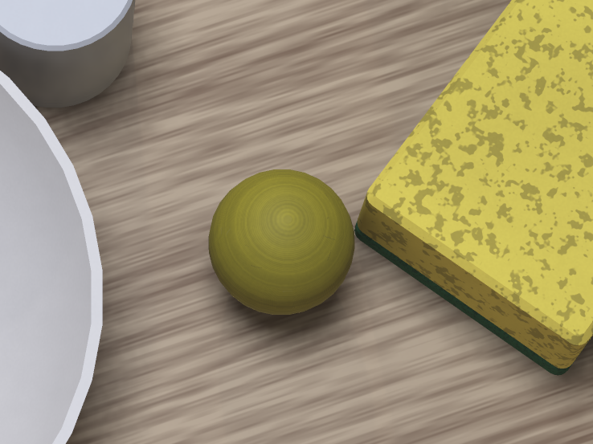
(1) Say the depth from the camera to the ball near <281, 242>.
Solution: Estimated at 790 mm.
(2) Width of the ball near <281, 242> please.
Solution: I'd put it at 39 mm.
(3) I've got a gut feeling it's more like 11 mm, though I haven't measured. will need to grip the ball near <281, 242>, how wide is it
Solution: 39 mm wide.
